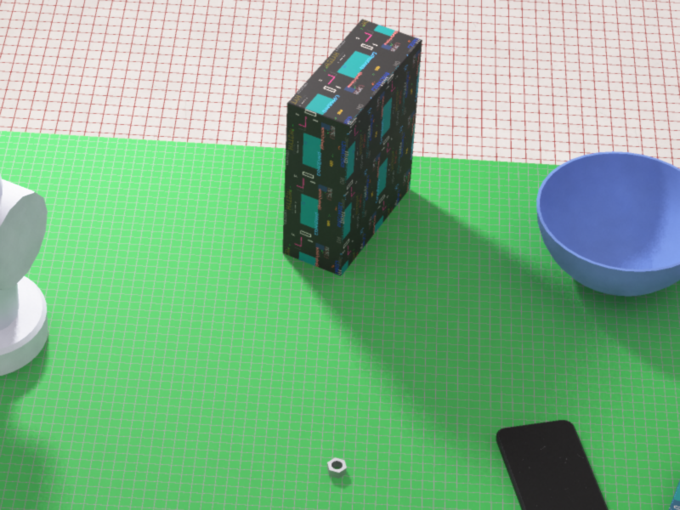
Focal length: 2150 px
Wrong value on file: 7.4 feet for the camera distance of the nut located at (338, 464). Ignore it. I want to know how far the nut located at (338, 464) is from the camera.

6.5 feet

